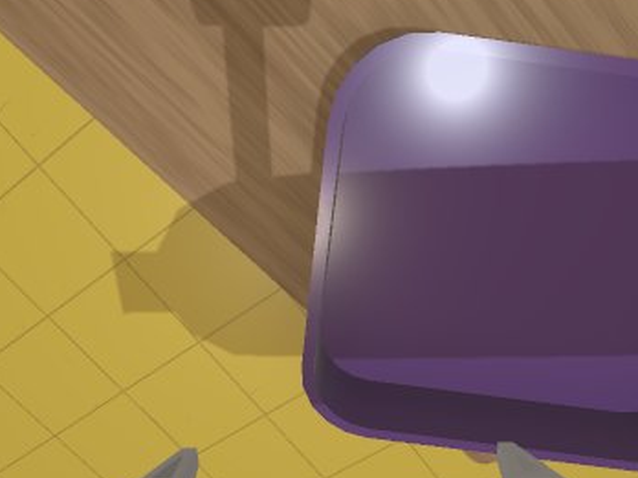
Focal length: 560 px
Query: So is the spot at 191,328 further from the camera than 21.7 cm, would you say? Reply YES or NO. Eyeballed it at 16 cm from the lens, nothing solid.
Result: YES
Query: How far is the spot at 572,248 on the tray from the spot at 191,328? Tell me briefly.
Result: My estimate is 18.7 cm.
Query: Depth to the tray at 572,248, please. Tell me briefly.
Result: The camera is 24.7 cm from the tray at 572,248.
